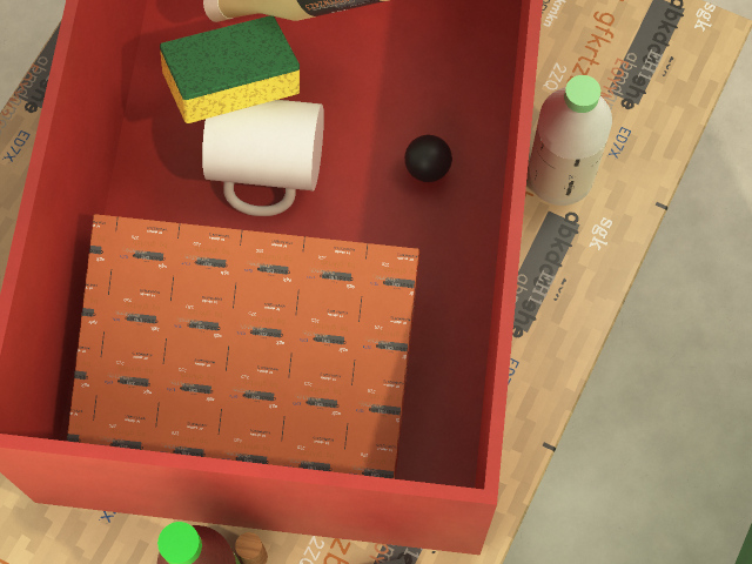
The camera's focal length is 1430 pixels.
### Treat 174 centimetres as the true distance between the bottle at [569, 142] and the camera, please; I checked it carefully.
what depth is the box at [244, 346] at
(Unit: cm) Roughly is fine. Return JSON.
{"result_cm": 171}

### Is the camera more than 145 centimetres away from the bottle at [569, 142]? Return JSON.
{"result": true}

